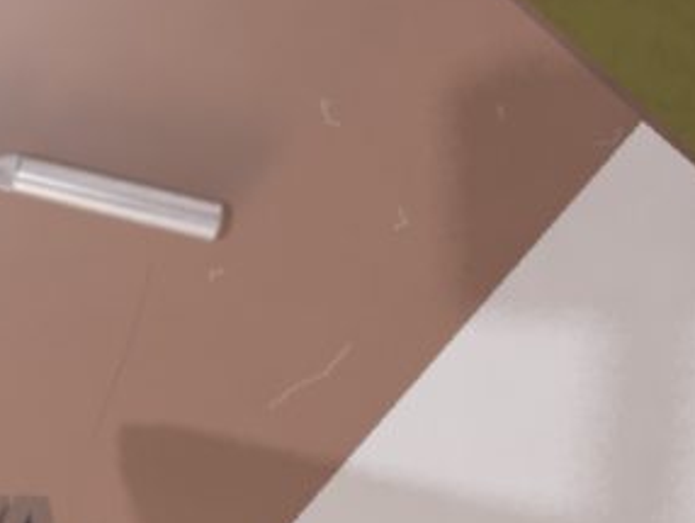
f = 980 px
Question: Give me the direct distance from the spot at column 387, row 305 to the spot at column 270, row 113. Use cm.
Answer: 4 centimeters.

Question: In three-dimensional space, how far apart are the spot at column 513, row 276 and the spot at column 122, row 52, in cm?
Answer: 7 centimeters.

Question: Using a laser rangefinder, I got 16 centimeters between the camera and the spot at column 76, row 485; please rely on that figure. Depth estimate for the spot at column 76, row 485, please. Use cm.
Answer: 16 centimeters.

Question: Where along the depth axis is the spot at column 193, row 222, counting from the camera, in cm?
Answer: 15 centimeters.

